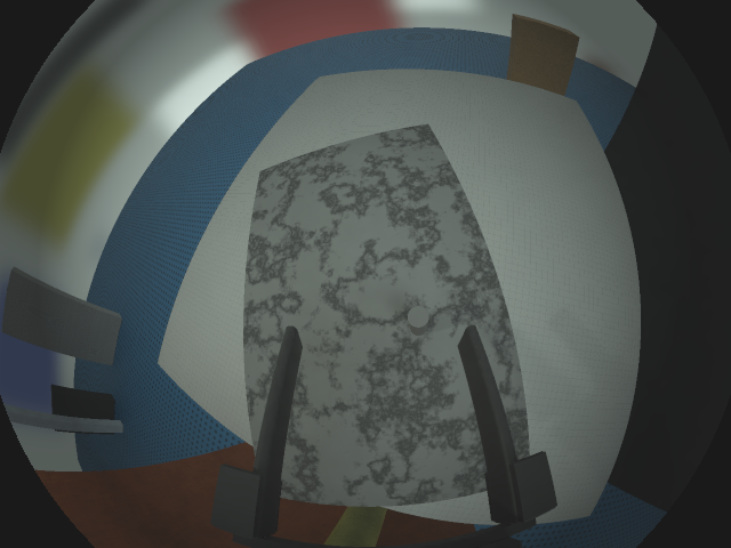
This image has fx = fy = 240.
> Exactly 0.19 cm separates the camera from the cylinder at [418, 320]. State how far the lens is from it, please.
About 0.19 meters, going by the photo. Is 0.19 cm a typo?
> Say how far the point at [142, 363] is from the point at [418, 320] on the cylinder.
1.99 meters
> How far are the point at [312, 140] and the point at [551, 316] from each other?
0.49 meters
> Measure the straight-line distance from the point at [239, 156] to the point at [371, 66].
1.58 meters
